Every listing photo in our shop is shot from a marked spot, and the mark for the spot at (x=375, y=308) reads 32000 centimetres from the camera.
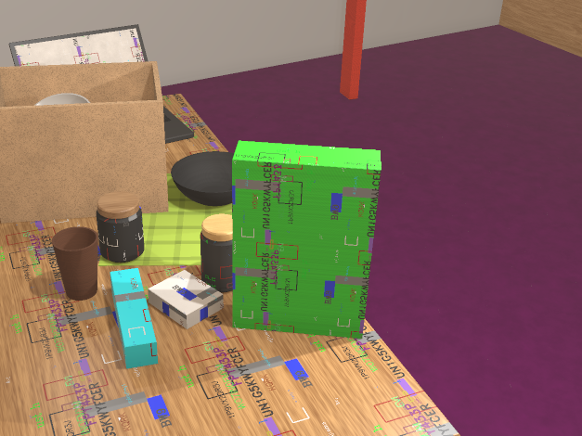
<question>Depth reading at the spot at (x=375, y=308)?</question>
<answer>That 32000 centimetres doesn't fit this picture. I'd estimate 249.9 centimetres.</answer>
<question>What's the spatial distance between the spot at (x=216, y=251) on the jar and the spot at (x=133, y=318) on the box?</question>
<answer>16.8 centimetres</answer>
